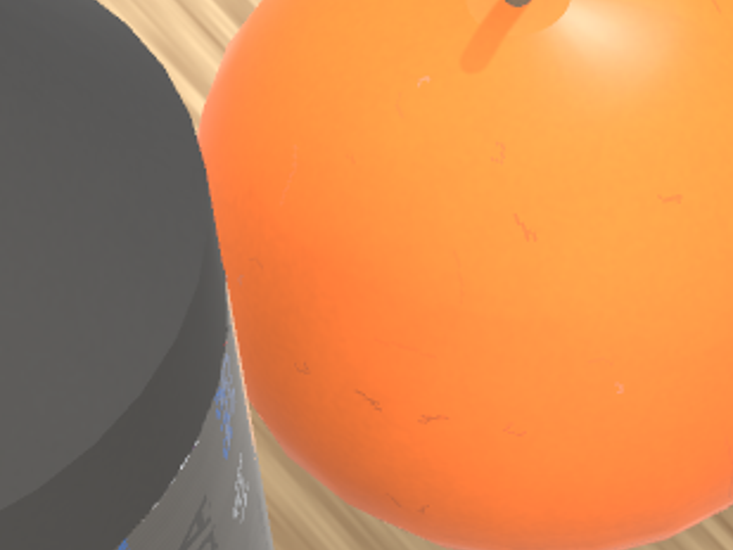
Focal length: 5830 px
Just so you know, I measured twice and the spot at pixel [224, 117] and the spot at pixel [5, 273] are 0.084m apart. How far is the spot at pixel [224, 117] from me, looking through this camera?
about 0.496m
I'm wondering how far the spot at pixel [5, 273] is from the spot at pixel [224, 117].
0.084m
